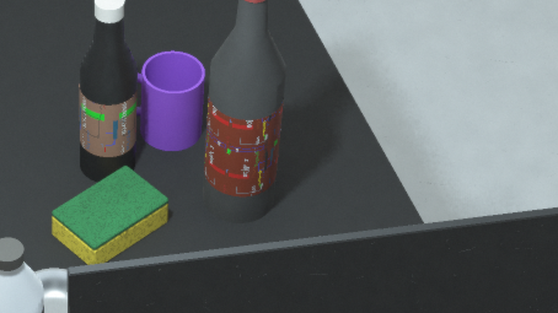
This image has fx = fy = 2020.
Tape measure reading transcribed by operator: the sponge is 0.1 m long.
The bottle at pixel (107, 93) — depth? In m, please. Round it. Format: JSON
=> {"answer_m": 1.9}
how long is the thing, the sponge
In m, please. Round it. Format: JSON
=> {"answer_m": 0.1}
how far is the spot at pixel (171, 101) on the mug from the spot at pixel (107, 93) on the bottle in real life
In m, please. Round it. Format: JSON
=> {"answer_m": 0.1}
